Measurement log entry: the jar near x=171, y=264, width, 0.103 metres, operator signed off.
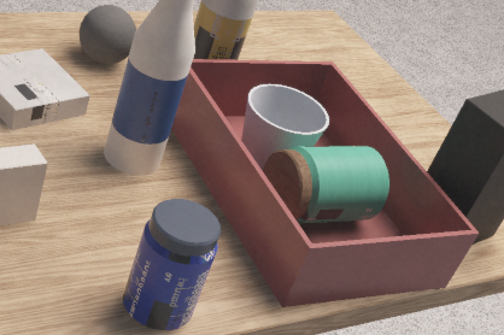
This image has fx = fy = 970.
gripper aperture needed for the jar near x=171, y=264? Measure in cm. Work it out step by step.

True span ≈ 10.3 cm (as stated)
There's nothing to calculate: the width is 10.3 cm.
